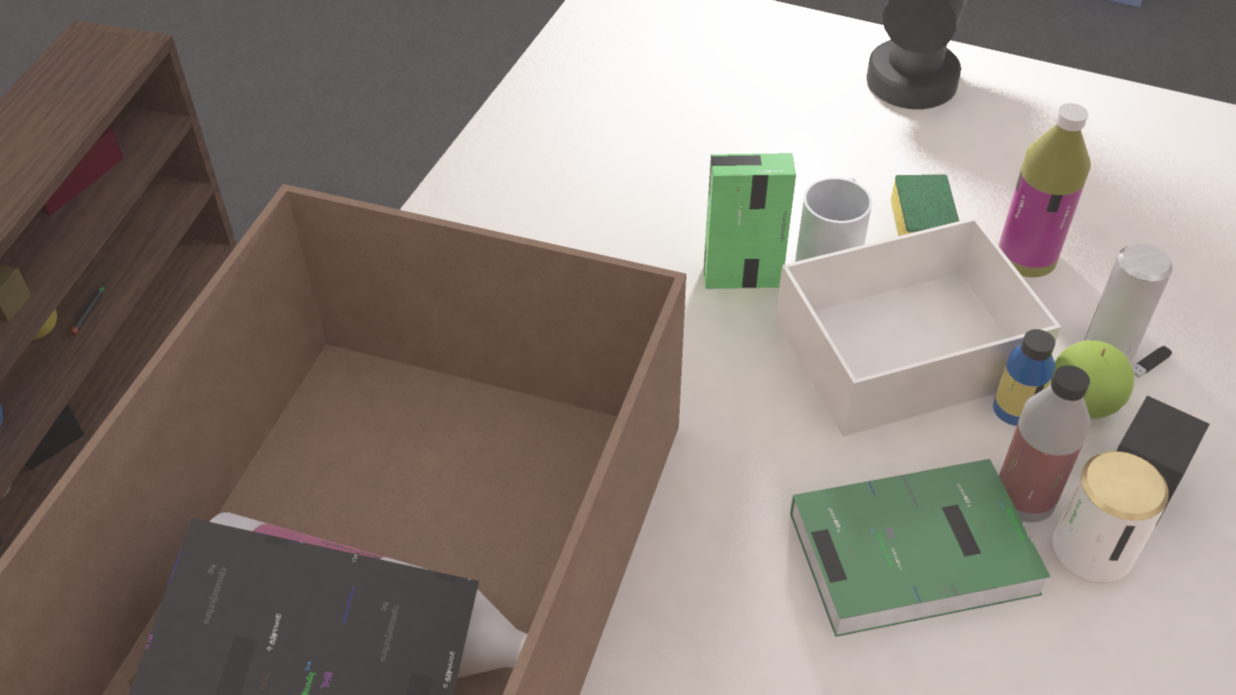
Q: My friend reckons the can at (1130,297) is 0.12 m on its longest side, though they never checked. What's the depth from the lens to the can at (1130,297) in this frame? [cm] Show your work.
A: Actual size ≈ 11.1 cm
Edges: (1109, 344), (1152, 246)
Apparent size = √((1152 - 1109)² + (344 - 246)²) = 107 px
Focal length ≈ 1280 px
Distance = focal length × actual size / apparent size = 1280 × 11.1 / 107 = 132.8 cm
